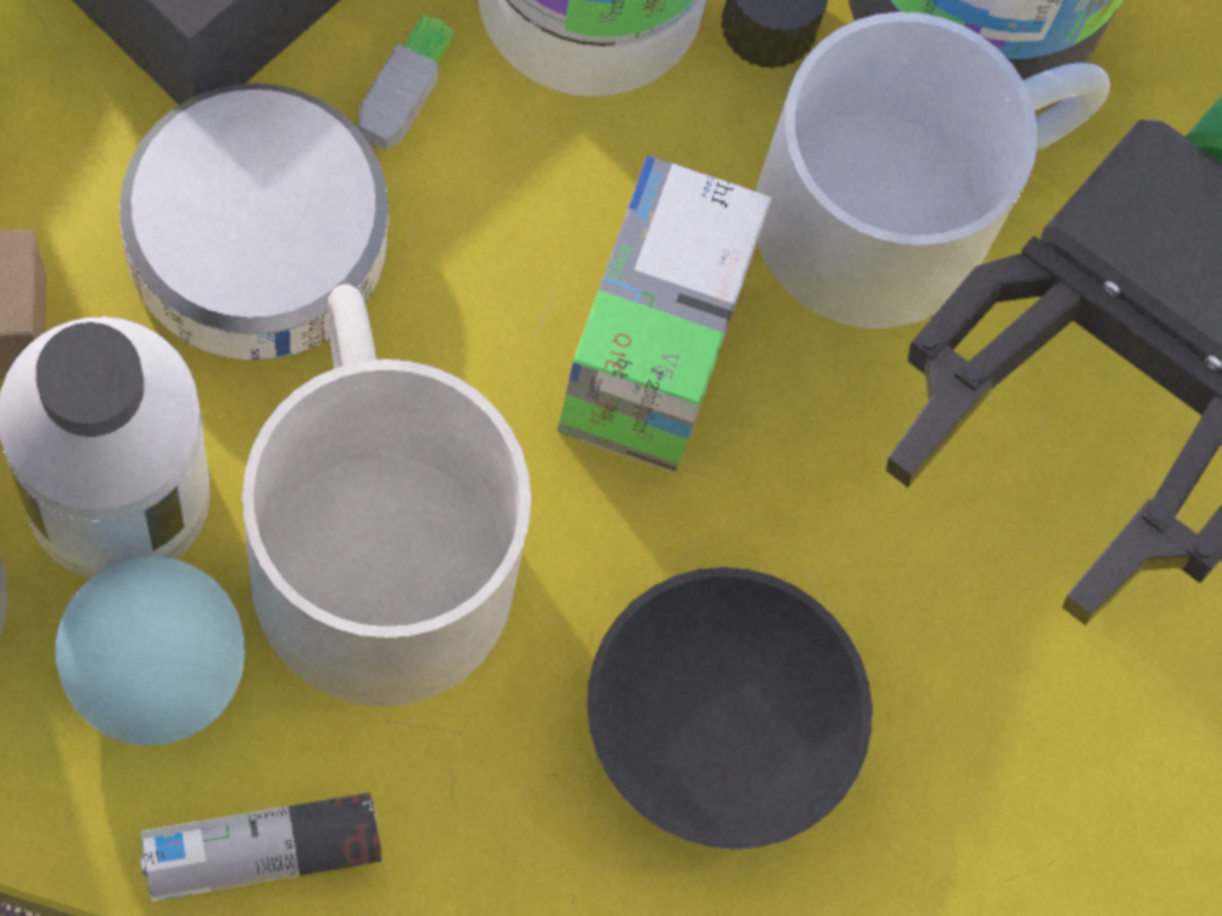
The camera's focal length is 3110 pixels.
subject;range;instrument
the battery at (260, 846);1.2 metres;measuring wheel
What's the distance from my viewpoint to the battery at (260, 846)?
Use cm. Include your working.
Depth ≈ 120.0 cm (as stated)
So the depth is 120.0 cm.
